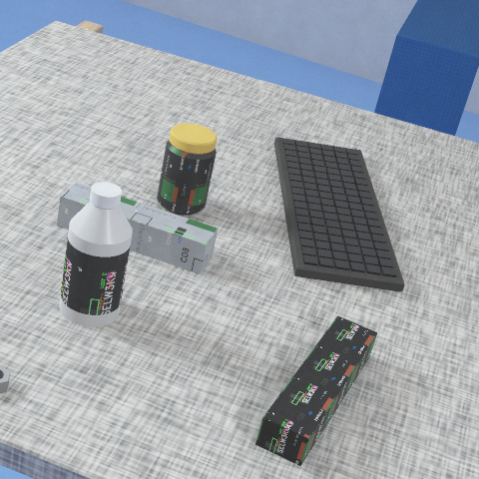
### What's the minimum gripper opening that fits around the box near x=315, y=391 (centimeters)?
4.9 cm

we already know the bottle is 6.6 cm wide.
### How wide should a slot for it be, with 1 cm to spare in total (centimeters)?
7.6 cm

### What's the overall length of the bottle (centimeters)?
16.3 cm

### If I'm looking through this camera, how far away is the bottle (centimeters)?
104.8 cm

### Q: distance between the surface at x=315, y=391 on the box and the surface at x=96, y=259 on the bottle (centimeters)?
26.5 cm

